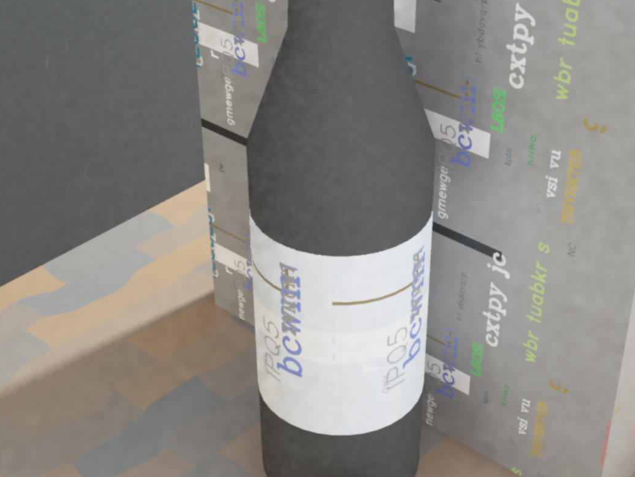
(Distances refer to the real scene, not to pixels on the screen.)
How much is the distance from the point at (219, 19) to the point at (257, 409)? Around 154 mm.
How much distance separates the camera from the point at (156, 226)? 579 mm.
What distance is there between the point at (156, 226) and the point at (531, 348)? About 237 mm apart.
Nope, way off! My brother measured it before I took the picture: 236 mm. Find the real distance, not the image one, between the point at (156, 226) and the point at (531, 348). 236 mm, as you mentioned.
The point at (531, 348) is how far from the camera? The depth is 402 mm.
